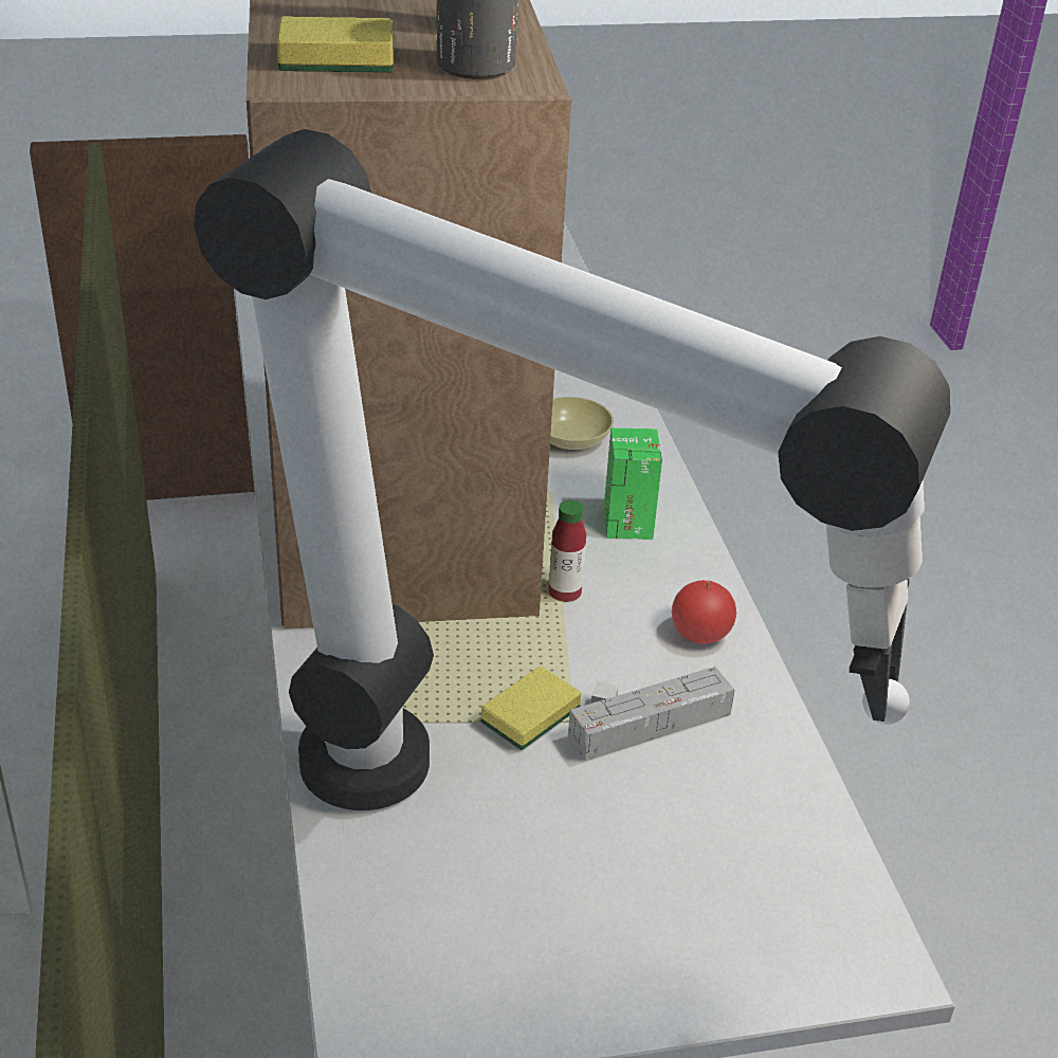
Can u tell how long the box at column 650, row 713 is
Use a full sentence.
Along its longest axis, the box at column 650, row 713 measures 0.2 meters.
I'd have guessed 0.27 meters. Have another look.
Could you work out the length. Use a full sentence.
The true length of the box at column 650, row 713, not its pixel size, is 0.2 meters.
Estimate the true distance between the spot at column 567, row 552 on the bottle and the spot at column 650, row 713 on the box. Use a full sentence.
The 3D distance between the spot at column 567, row 552 on the bottle and the spot at column 650, row 713 on the box comes to 0.26 meters.
